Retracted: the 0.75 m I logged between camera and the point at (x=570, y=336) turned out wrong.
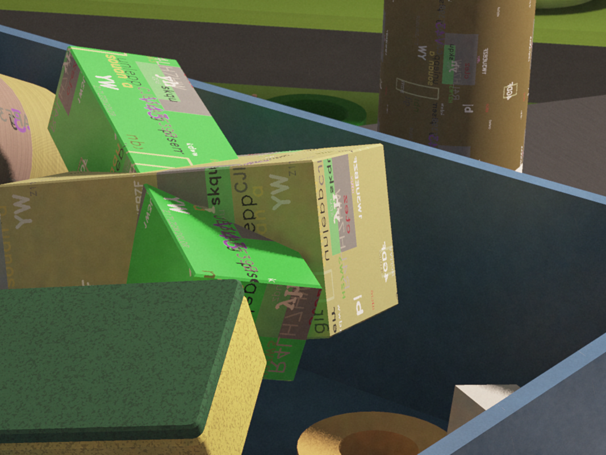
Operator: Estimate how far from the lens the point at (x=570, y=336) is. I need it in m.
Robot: 0.871
